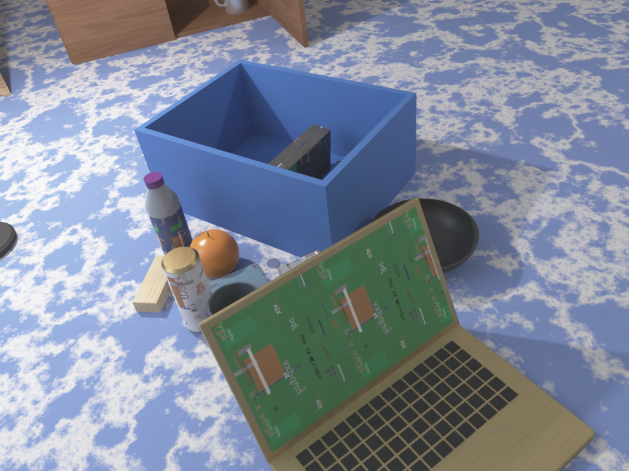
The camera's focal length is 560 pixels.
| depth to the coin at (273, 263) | 937 mm |
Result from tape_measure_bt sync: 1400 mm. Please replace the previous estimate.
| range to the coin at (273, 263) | 1400 mm |
